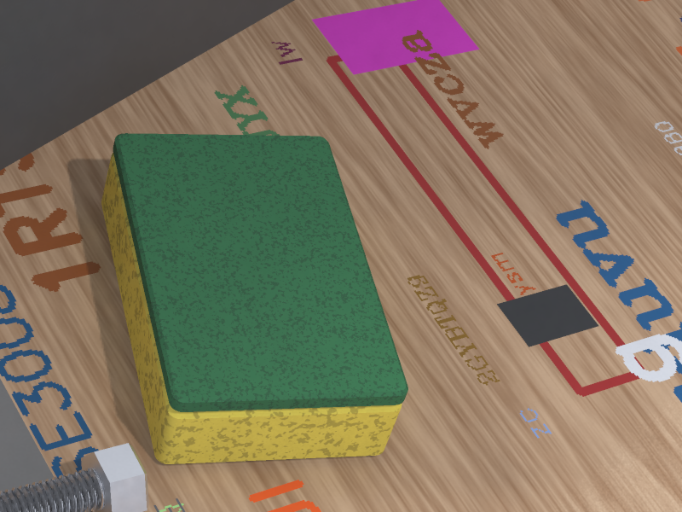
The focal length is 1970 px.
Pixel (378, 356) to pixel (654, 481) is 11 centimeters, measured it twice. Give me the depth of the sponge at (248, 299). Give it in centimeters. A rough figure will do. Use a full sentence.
The camera sees the sponge at (248, 299) at a depth of 63 centimeters.

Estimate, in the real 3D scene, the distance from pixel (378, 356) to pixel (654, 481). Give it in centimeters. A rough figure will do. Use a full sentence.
The segment joining pixel (378, 356) and pixel (654, 481) has a length of 11 centimeters.

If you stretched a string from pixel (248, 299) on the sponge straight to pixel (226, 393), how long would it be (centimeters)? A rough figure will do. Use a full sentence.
The distance from pixel (248, 299) on the sponge to pixel (226, 393) is 4 centimeters.

